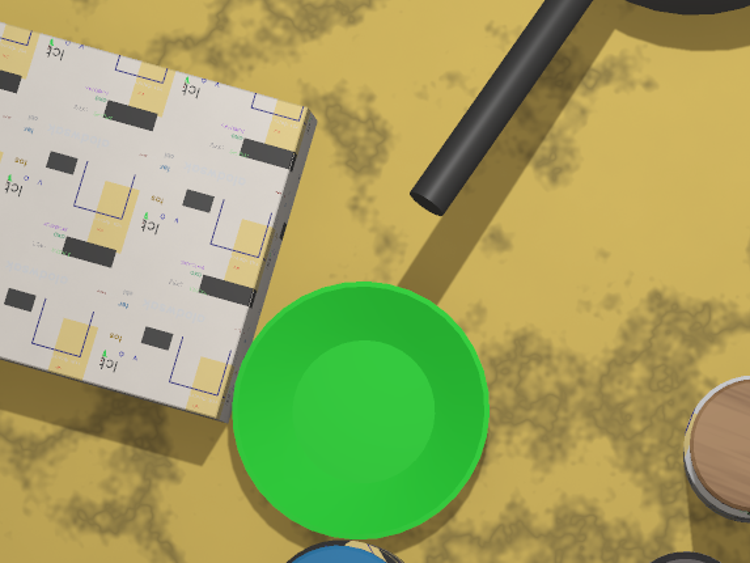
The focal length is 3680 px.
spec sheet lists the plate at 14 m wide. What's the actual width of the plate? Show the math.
14 m can't be right, so I'll go by the picture.
Distance from the camera ≈ 207.8 cm
Opposite edges: (233, 410), (488, 410)
Span in pixels = 488 − 233 = 255 px
True span = distance from the camera × span in pixels ÷ focal length = 207.8 × 255 ÷ 3680 = 14.4 cm
